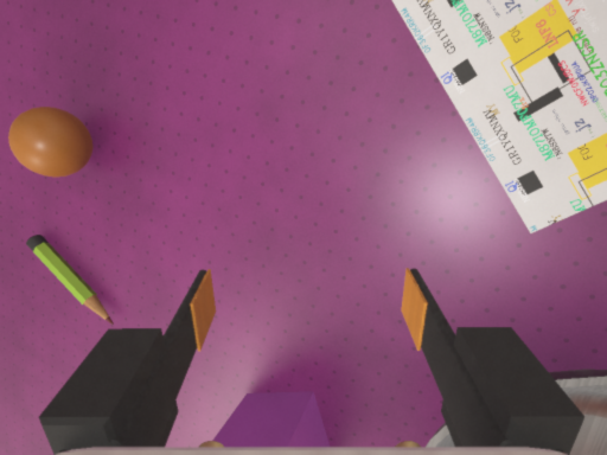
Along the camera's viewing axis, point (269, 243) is 19.6 centimeters out.
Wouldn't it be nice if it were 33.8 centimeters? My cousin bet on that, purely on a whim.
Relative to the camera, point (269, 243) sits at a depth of 19.6 centimeters.
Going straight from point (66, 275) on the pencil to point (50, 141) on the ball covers 10.2 centimeters.
